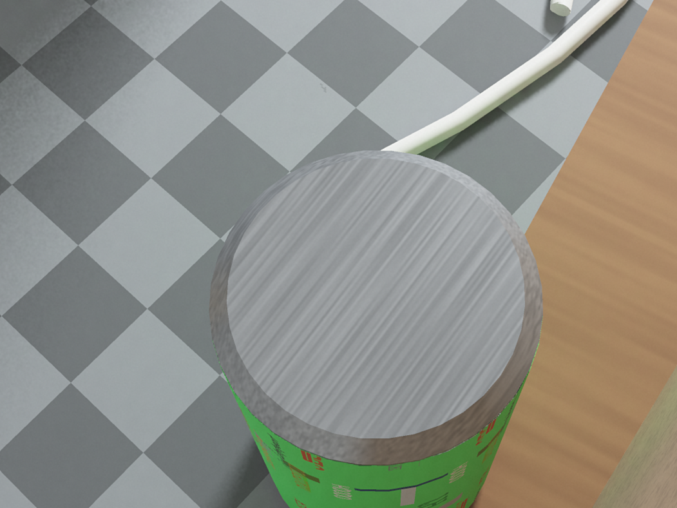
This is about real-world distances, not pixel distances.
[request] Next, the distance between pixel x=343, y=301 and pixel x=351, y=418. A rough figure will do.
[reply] 1 in
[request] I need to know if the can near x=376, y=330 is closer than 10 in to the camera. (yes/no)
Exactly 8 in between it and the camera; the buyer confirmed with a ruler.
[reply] Yes
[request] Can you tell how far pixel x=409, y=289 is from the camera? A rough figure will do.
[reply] 8 in
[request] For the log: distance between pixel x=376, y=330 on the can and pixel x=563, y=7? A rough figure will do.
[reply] 7 in
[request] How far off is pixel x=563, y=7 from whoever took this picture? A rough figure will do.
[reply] 14 in
